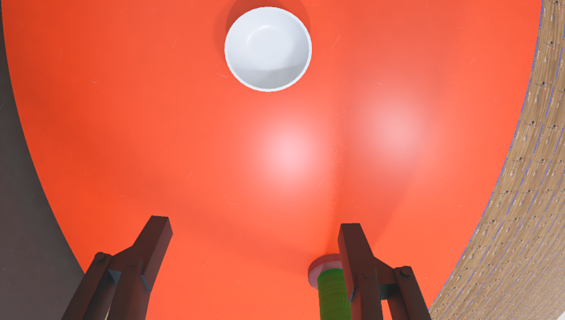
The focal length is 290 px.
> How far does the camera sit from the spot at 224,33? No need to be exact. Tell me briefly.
About 0.31 m.
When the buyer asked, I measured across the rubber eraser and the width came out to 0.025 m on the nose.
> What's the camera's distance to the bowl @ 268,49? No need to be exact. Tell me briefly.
0.31 m, roughly.
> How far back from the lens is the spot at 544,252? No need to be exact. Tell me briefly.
Looks like 1.71 m.
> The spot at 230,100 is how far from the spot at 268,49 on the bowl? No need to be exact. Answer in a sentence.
It comes to 0.08 m.
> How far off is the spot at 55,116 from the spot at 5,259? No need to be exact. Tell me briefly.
About 0.32 m.
